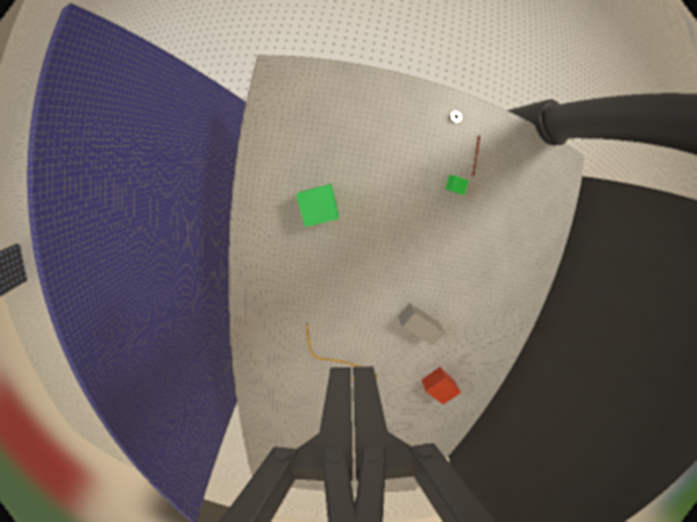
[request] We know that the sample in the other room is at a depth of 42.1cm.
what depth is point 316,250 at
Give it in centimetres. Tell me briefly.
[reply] 41.6cm or so.
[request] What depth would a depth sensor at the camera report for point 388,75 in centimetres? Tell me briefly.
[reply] That's 32.6cm.
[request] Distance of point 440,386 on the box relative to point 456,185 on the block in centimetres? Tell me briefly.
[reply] Roughly 39.2cm in a straight line.
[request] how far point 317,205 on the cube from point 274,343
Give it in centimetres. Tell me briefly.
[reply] Roughly 28.4cm.
